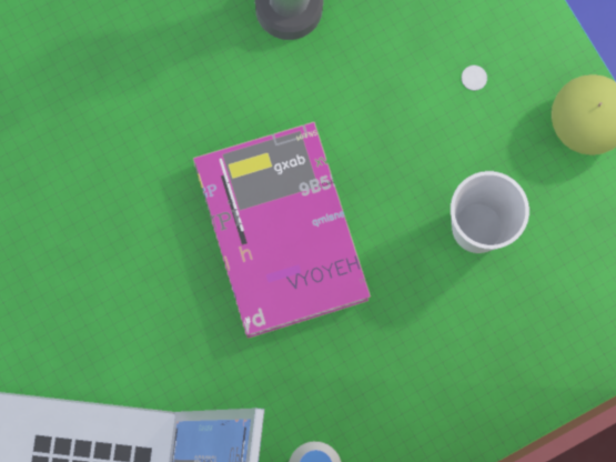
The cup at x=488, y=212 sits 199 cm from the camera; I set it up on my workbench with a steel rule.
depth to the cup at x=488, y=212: 199 cm
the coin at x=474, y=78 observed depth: 202 cm
